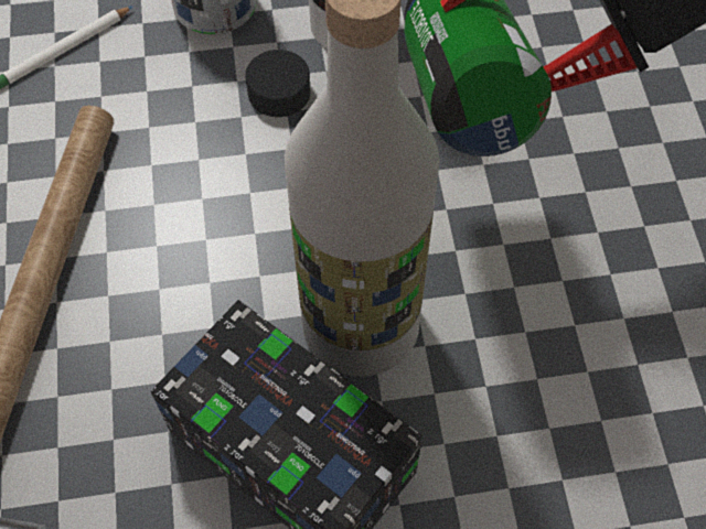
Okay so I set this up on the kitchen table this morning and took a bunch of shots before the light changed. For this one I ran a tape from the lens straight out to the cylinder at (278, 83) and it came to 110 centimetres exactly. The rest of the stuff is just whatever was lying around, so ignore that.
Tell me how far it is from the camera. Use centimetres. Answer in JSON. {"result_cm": 110}
